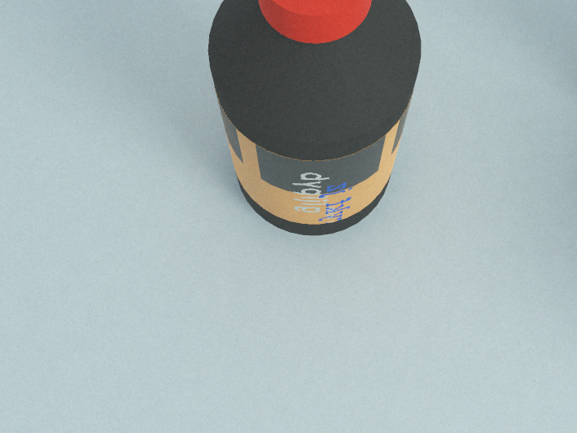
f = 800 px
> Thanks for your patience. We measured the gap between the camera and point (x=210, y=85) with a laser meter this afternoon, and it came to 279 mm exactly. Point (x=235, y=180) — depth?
The camera depth at point (x=235, y=180) is 268 mm.
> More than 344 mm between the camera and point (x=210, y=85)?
nope
